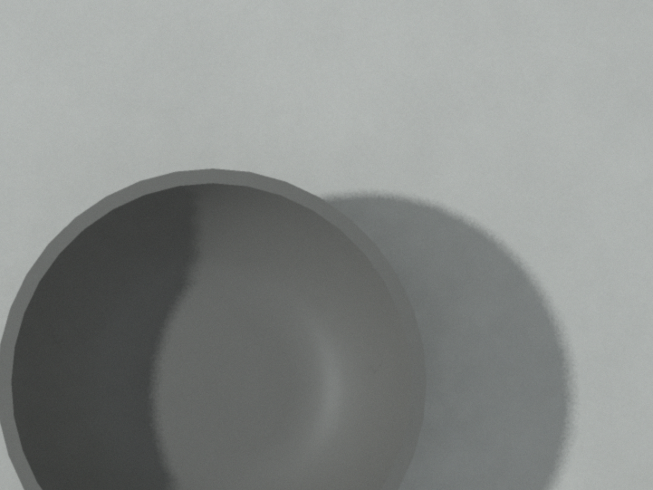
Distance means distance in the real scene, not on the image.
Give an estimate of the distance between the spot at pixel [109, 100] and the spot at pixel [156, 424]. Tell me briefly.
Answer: 7.1 centimetres or so.
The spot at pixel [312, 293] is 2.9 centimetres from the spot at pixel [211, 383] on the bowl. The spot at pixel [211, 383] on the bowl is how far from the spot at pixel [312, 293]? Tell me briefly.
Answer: According to the information above, 2.9 centimetres.
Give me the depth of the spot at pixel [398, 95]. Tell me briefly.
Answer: Depth: 47.5 centimetres.
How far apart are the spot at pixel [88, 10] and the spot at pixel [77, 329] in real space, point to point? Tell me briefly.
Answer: 7.1 centimetres
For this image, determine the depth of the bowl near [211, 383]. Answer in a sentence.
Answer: The camera is 46.5 centimetres from the bowl near [211, 383].
